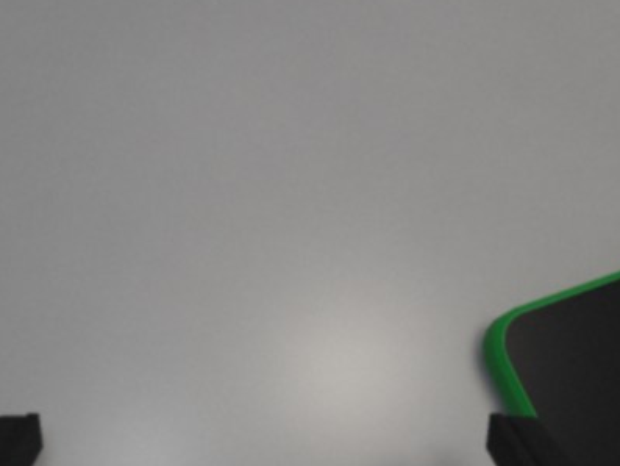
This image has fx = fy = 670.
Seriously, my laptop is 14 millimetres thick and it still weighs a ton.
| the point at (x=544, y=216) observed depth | 190 millimetres. |
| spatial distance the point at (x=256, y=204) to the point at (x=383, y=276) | 37 millimetres. |
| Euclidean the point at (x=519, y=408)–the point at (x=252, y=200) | 80 millimetres. |
